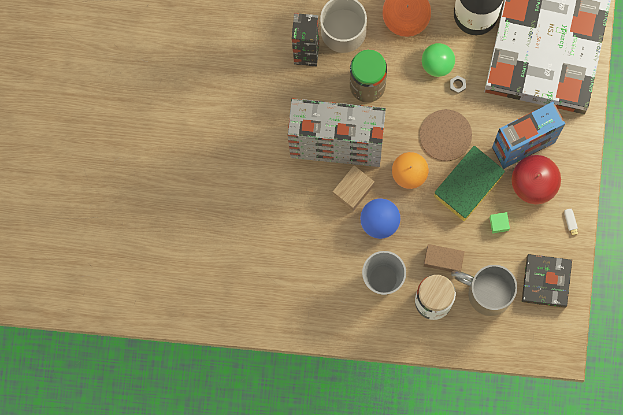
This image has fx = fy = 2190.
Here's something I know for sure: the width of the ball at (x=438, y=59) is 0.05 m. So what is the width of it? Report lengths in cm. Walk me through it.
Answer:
Real size ≈ 5.0 cm, as given
There's nothing to calculate: the width is 5.0 cm.
